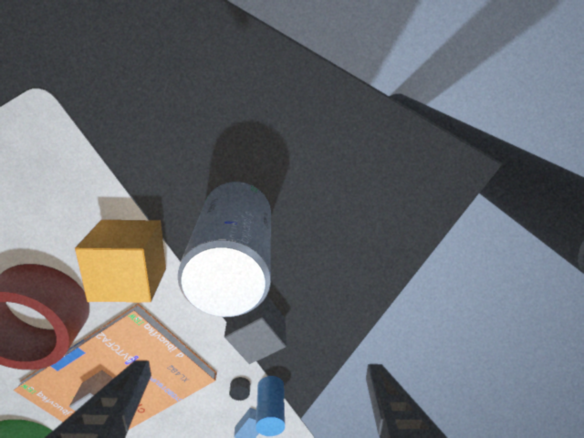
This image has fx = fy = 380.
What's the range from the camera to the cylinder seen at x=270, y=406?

44 cm

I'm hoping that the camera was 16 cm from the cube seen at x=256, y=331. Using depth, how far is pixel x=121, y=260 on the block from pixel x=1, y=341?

19 cm

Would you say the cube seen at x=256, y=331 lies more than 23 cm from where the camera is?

yes

